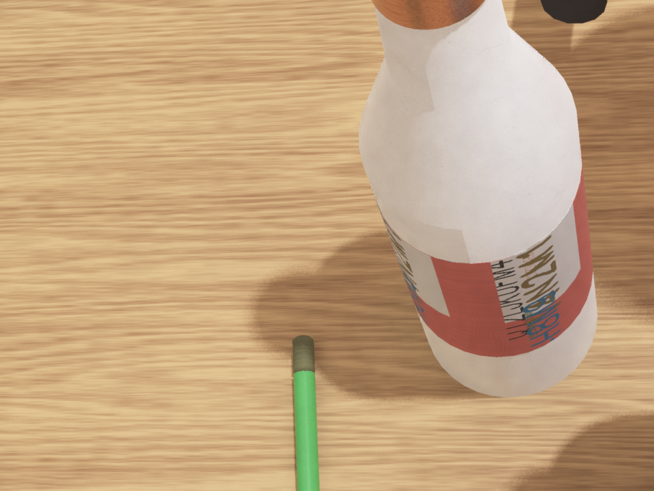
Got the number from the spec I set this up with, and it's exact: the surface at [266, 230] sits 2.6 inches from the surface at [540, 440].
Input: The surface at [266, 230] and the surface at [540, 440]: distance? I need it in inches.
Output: 2.6 inches.
